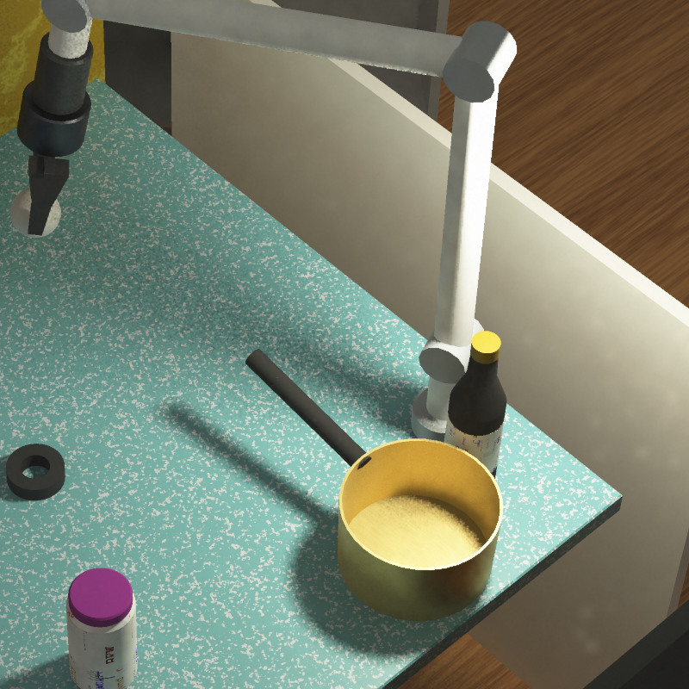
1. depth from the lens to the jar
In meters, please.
2.5
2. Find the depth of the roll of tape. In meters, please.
2.74
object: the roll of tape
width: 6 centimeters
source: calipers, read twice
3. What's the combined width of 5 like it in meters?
0.3
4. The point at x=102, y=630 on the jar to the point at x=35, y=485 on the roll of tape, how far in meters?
0.27
